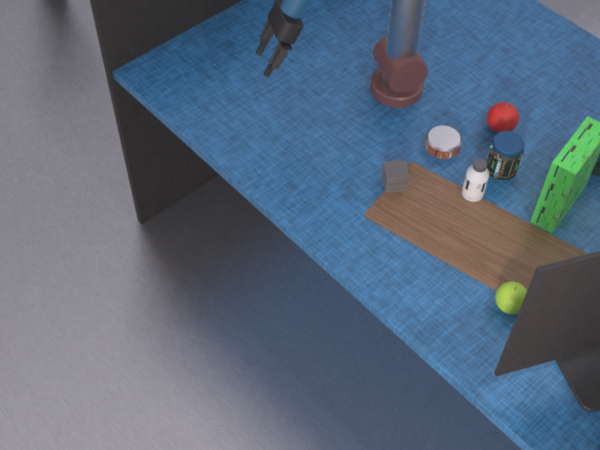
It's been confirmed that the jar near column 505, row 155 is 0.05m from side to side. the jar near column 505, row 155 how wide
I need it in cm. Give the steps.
Actual span ≈ 5.0 cm (as stated)
No estimate is needed, so the answer is 5.0 cm.
